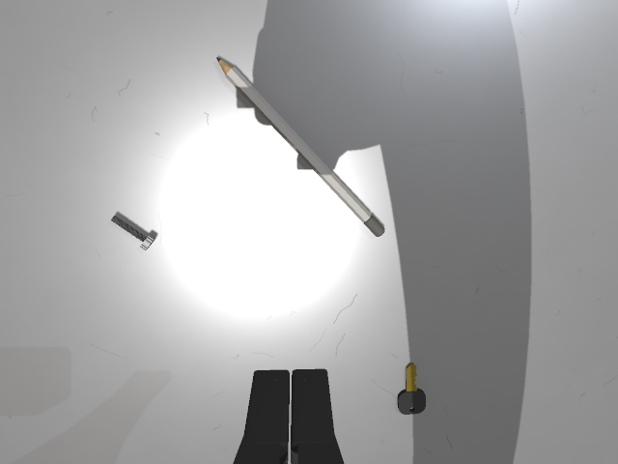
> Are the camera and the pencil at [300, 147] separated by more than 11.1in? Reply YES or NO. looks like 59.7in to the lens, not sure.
NO
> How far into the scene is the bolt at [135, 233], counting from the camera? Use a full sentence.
The camera sees the bolt at [135, 233] at a depth of 9.1in.
